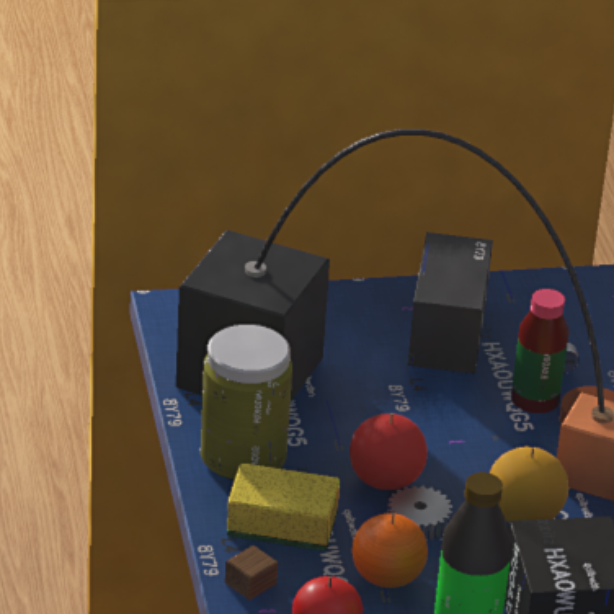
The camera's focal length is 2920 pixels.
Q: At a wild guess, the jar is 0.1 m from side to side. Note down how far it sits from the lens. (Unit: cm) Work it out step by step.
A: Physical span ≈ 7.9 cm
Opposite edges: (202, 400), (290, 404)
Apparent span = √((290 − 202)² + (404 − 400)²) = 88 px
Distance from the camera = focal length × physical span ÷ apparent span = 2920 × 7.9 ÷ 88 = 262.1 cm
